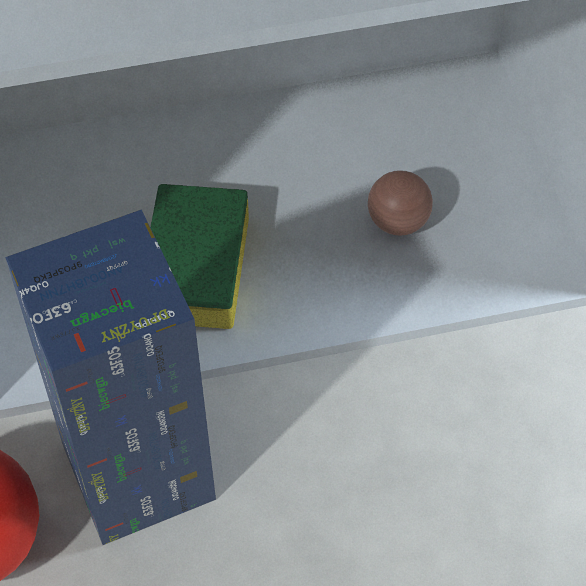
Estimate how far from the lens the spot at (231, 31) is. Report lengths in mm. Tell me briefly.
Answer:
About 647 millimetres.
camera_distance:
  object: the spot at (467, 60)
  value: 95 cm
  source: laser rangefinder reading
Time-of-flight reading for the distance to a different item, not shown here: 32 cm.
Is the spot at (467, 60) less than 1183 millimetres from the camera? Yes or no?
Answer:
Yes.
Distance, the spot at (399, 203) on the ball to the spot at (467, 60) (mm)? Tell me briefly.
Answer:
I get 160 millimetres.
